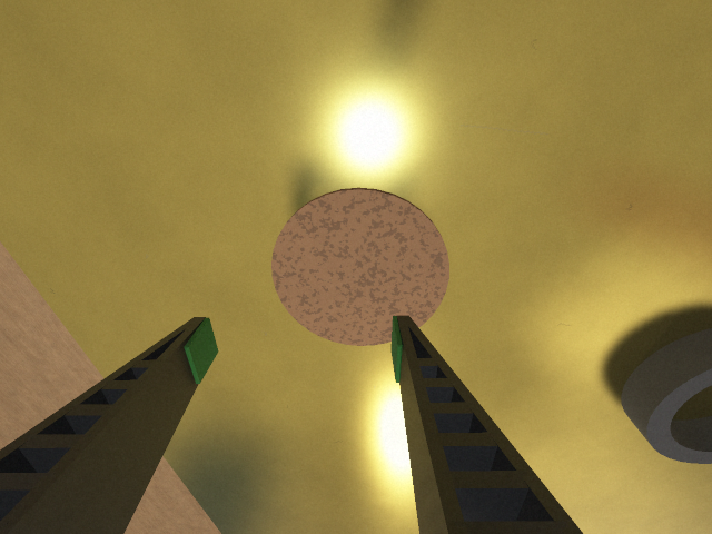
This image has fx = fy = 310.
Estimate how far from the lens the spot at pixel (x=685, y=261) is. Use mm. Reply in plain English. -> Measured from the camera, the spot at pixel (x=685, y=261) is 175 millimetres away.
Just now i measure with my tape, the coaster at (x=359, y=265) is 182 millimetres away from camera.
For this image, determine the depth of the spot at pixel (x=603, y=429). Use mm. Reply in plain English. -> The distance from the camera to the spot at pixel (x=603, y=429) is 243 millimetres.
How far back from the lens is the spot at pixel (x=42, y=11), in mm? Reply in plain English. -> The distance from the camera to the spot at pixel (x=42, y=11) is 136 millimetres.
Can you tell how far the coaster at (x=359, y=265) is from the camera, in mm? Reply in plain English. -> The coaster at (x=359, y=265) has a depth from the camera of 182 millimetres.
